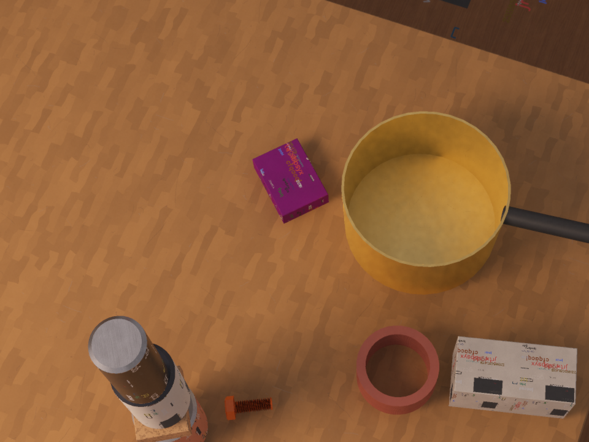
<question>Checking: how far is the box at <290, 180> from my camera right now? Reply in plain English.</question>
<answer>The box at <290, 180> is at a depth of 57.6 in.</answer>
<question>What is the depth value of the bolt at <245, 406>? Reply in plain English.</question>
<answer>The range from the camera to the bolt at <245, 406> is 54 in.</answer>
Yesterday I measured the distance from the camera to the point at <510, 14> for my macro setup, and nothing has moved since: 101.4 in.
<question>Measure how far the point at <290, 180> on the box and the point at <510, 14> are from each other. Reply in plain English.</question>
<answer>The Euclidean distance from the point at <290, 180> on the box to the point at <510, 14> measures 50.5 in.</answer>
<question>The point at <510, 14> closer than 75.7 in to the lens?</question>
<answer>No</answer>
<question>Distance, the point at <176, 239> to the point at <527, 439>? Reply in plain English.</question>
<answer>The point at <176, 239> and the point at <527, 439> are 19.7 in apart.</answer>
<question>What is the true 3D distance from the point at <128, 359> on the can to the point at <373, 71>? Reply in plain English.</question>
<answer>Straight-line distance, the point at <128, 359> on the can to the point at <373, 71>: 26.6 in.</answer>
